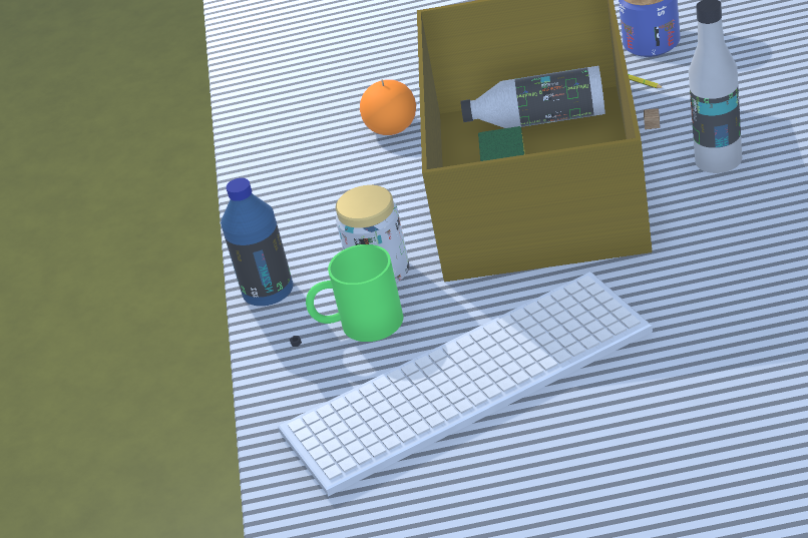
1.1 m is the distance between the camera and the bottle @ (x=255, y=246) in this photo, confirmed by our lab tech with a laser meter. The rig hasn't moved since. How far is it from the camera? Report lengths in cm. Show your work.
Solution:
Depth = 110.0 cm (as stated)
There's nothing to calculate: the depth is 110.0 cm.
